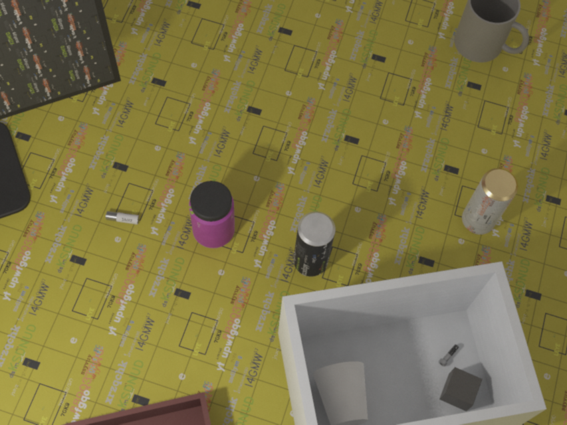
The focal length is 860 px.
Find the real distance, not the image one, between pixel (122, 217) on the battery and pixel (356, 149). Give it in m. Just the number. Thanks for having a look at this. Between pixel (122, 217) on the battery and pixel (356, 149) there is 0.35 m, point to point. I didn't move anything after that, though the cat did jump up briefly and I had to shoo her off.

0.35

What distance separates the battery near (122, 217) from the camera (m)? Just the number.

1.19

